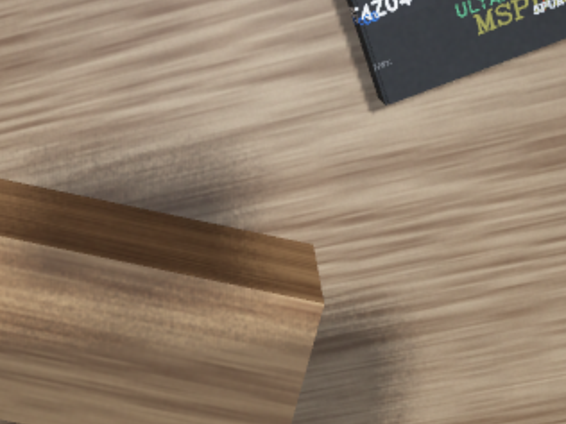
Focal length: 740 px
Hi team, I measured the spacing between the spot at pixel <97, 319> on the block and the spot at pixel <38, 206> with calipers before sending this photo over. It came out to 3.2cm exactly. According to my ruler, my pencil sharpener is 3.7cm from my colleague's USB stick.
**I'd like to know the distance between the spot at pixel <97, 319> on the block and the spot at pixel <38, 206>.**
3.2cm.

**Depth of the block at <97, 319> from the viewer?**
Around 14.5cm.

